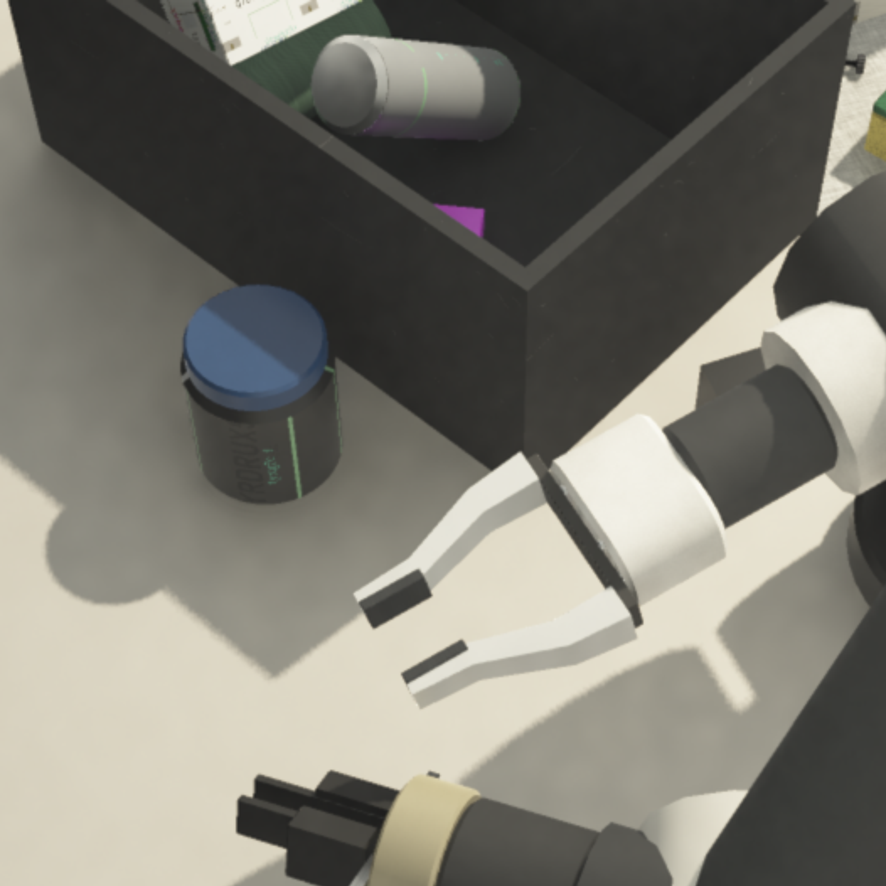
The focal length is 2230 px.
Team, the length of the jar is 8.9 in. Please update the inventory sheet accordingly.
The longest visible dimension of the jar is 8.9 in.
